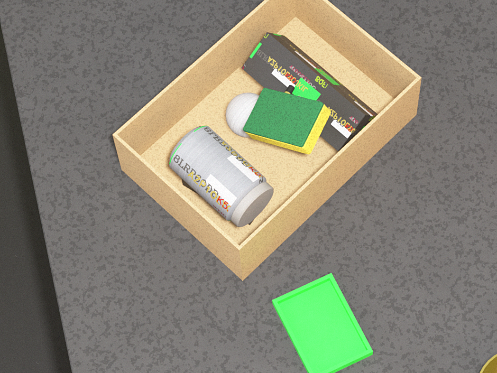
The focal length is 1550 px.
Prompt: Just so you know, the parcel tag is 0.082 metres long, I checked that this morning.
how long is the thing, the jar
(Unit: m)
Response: 0.16 metres

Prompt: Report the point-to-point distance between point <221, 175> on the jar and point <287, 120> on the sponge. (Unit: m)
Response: 0.13 metres

